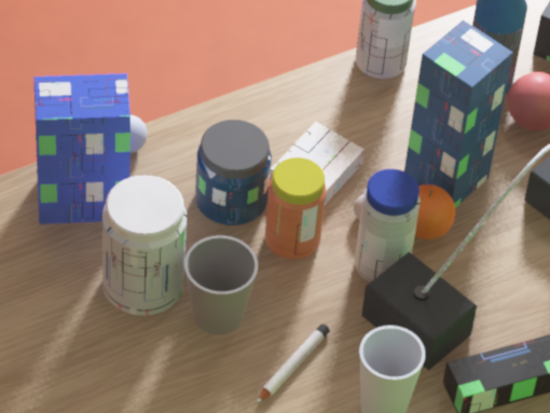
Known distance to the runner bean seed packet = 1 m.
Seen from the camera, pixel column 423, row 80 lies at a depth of 2.5 m.
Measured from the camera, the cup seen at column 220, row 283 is 2.5 m away.
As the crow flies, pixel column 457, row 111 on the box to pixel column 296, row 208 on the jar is 0.2 m.
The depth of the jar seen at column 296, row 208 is 2.5 m.
